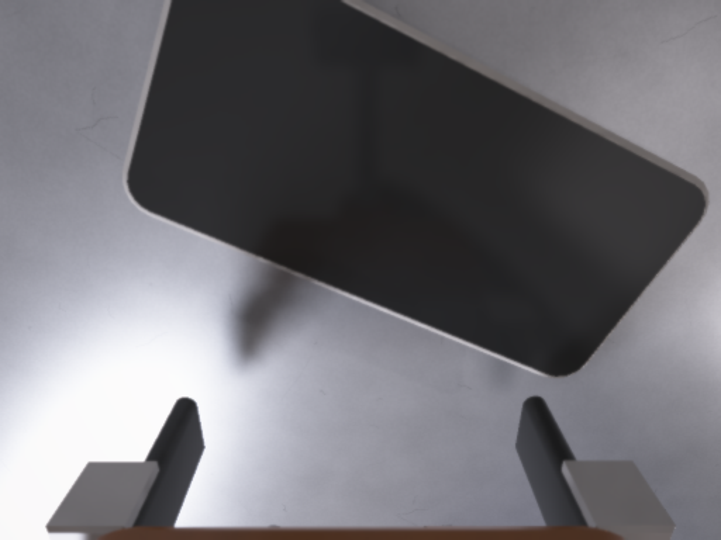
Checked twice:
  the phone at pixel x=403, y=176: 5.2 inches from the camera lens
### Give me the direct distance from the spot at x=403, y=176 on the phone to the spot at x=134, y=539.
4.1 inches

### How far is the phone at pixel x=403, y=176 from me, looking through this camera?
5.2 inches

